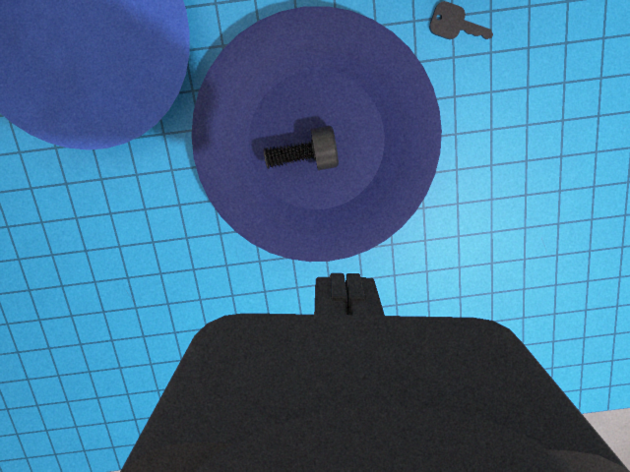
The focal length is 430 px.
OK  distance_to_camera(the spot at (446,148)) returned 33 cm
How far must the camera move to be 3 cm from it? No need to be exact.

30 cm

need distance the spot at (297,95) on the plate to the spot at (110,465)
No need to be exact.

38 cm

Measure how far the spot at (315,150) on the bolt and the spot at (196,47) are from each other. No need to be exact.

11 cm

